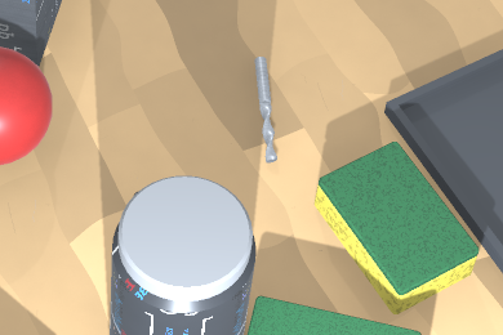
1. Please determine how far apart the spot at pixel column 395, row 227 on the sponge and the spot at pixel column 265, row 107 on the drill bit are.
13.8 cm
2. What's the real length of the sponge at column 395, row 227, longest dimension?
10.2 cm
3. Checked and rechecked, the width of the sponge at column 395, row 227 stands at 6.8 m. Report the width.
It looks closer to 6.8 cm, so I'd double-check that 6.8 m.
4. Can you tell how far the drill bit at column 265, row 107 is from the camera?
122.9 cm
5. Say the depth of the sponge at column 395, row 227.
114.9 cm
